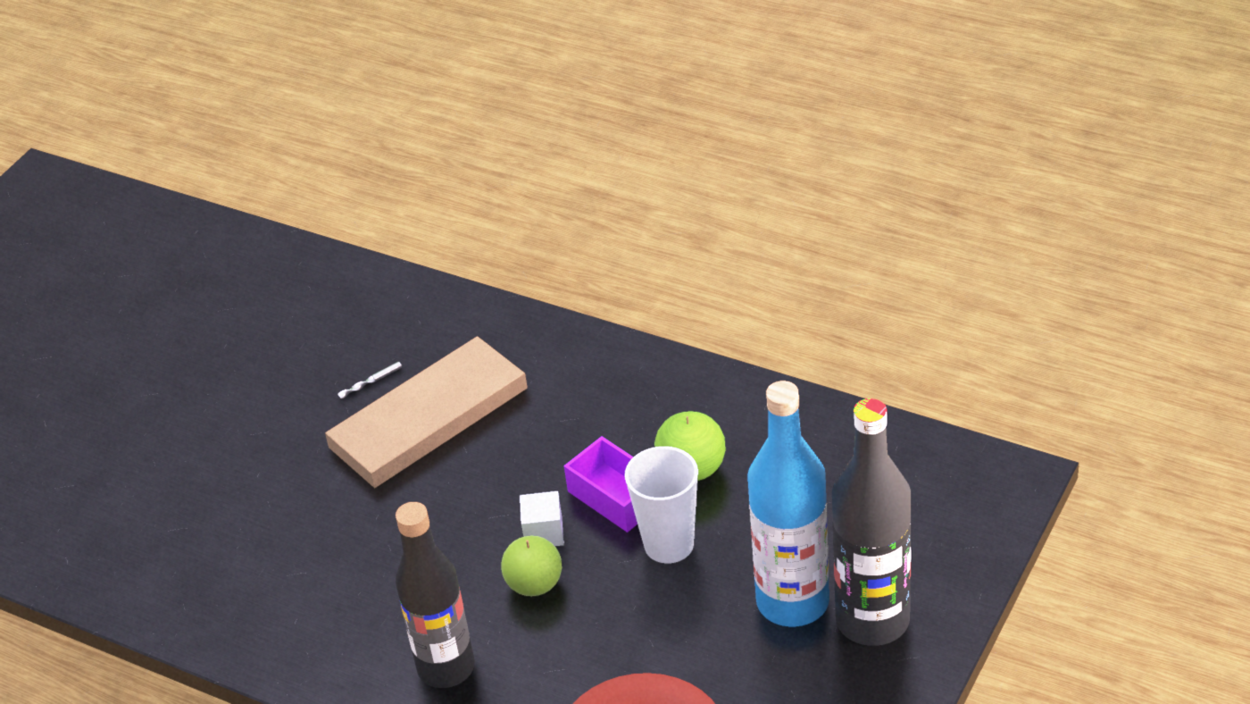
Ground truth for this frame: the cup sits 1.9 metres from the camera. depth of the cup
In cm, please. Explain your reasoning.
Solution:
Distance from the camera ≈ 190.0 cm (from the question)
So the depth is 190.0 cm.
